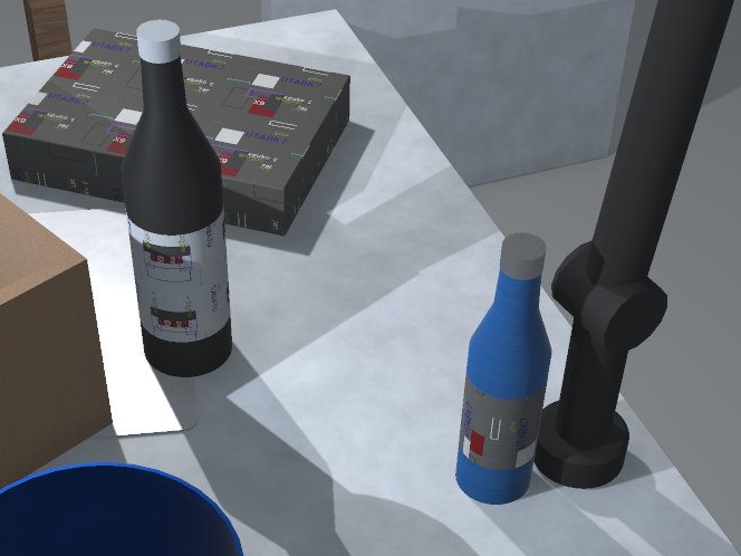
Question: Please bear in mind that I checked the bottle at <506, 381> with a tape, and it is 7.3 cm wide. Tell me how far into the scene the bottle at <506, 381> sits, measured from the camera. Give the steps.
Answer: Real span = 7.3 cm (from the question)
Endpoints: (467, 364), (548, 373)
Apparent span = √((548 - 467)² + (373 - 364)²) = 81 px
Focal length ≈ 1360 px
Depth = focal length · real span / apparent span = 1360 · 7.3 / 81 = 122.6 cm
